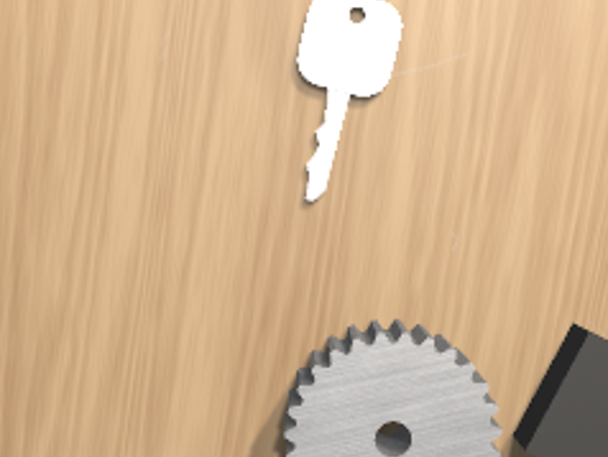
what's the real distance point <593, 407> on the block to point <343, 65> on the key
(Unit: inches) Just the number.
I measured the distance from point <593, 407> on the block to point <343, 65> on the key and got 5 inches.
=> 5
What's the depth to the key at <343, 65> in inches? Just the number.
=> 12.1
